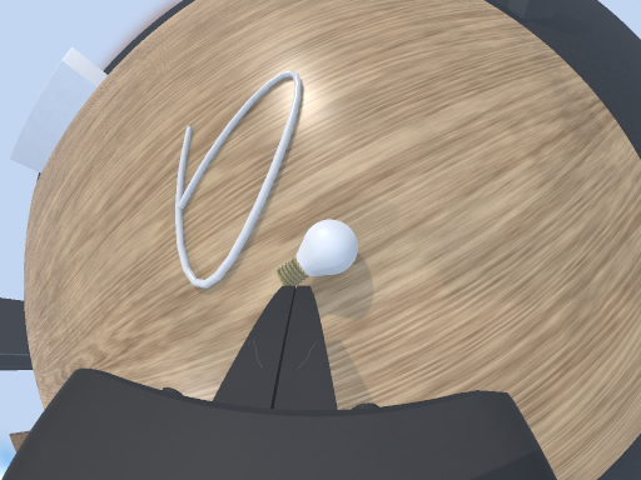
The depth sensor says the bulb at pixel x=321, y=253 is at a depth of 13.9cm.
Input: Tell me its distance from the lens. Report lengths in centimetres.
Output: 13.9cm
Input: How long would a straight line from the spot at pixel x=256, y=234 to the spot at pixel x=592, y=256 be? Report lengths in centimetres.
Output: 28.1cm
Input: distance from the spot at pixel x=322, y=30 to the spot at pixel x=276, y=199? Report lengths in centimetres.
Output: 22.8cm
